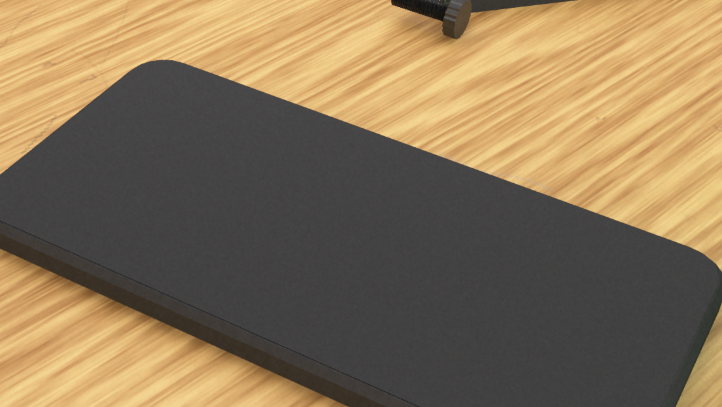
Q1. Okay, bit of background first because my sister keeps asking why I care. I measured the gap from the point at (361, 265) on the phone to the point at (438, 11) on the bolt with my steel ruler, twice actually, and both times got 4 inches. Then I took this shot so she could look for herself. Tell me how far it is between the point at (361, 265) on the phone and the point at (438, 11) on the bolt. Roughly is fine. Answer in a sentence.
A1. From the point at (361, 265) on the phone to the point at (438, 11) on the bolt it is 4 inches.

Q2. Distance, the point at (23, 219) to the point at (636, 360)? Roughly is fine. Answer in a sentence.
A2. Measured in 3D, the distance from the point at (23, 219) to the point at (636, 360) is 5 inches.

